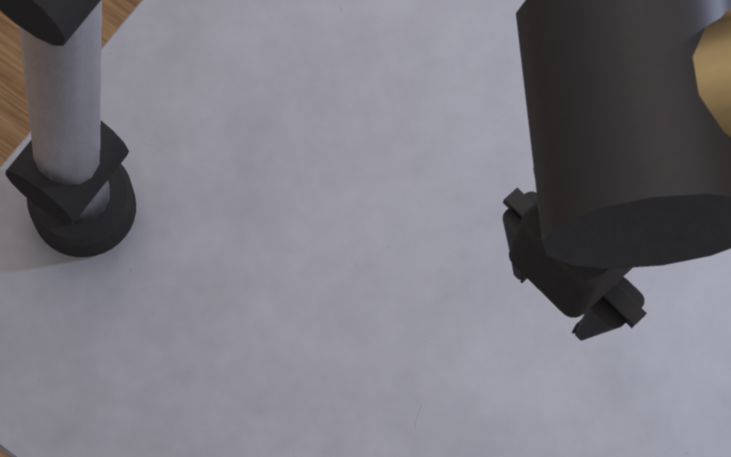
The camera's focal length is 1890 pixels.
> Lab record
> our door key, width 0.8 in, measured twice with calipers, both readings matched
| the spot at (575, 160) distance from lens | 32.5 in |
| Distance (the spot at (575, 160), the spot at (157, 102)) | 26.3 in |
